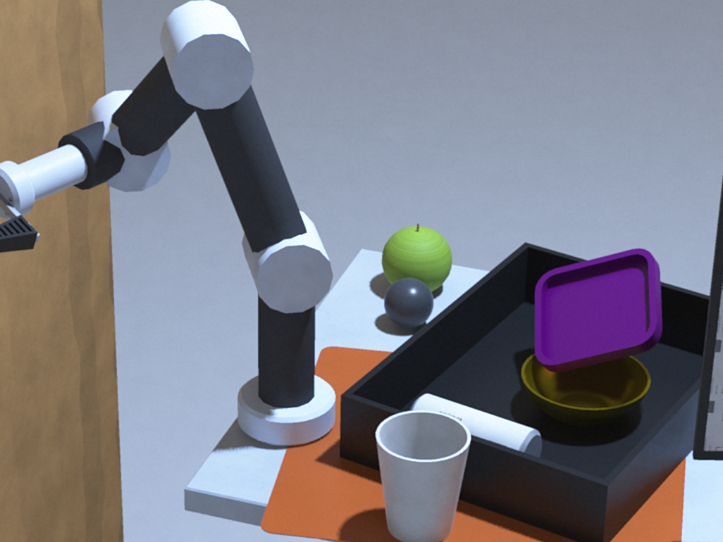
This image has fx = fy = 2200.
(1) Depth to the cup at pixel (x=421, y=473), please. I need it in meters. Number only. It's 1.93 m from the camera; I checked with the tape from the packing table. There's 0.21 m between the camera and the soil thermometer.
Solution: 1.93
